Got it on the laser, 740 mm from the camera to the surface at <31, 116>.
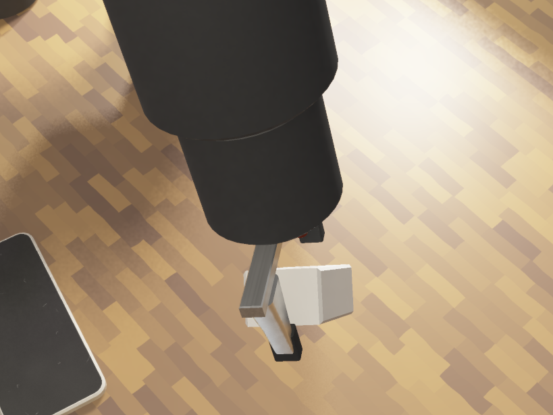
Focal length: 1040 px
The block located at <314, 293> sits 363 mm from the camera.
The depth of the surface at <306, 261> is 673 mm.
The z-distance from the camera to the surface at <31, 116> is 740 mm.
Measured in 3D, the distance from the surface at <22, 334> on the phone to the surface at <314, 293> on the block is 329 mm.
